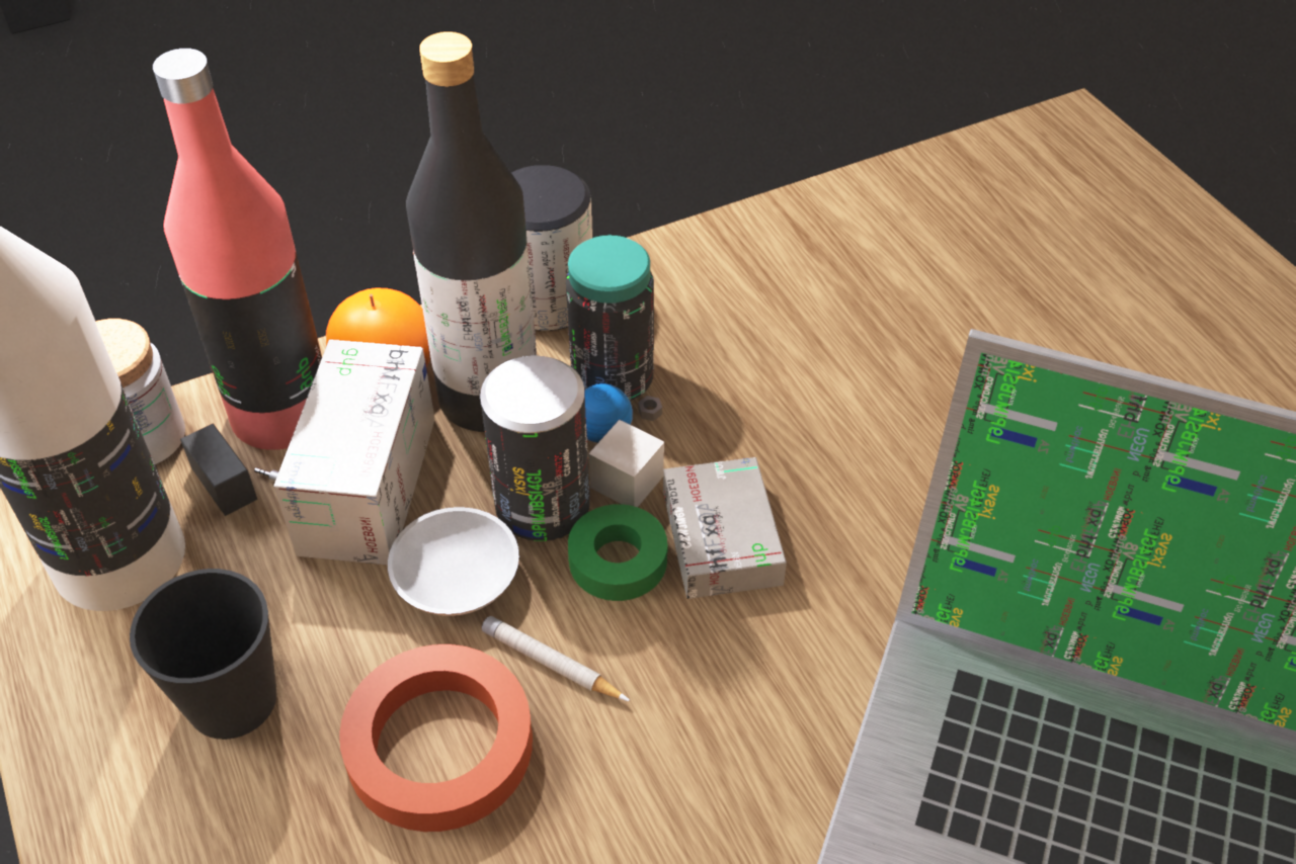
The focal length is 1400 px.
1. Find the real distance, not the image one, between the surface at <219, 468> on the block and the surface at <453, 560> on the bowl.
6.8 inches
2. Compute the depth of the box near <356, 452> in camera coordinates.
35.9 inches
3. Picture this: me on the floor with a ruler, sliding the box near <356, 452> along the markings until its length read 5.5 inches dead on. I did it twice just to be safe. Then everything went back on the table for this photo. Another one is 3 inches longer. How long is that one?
8.5 inches
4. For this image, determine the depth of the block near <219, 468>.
34.7 inches
